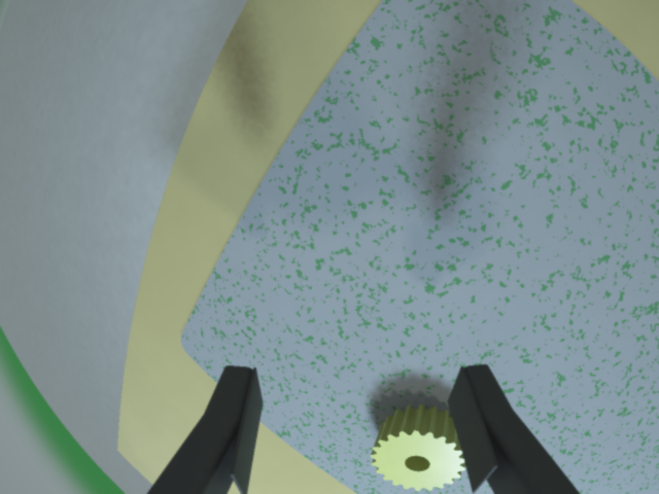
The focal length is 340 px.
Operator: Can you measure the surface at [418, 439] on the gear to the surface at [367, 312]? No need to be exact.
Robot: Roughly 7 cm.
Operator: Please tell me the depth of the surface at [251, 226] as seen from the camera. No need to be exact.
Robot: Estimated at 18 cm.
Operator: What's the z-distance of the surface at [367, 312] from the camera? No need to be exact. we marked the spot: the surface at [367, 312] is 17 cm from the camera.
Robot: The camera is 17 cm from the surface at [367, 312].
